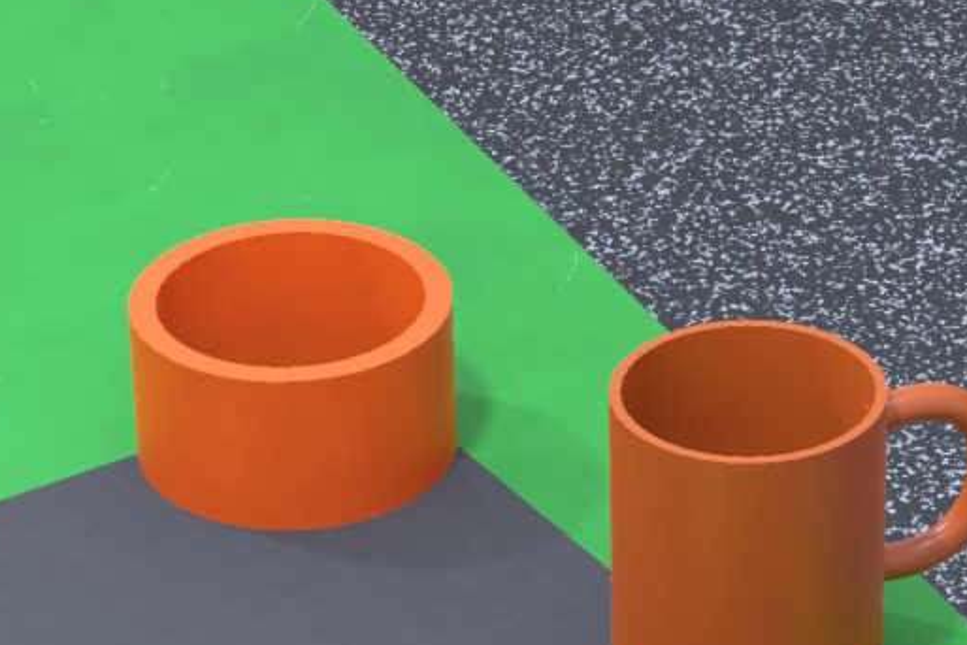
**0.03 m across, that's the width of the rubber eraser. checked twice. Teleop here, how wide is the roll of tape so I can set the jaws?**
~0.09 m

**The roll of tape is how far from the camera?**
~1.56 m

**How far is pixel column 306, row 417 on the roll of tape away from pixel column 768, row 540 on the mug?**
~0.16 m

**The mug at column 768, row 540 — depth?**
~1.46 m

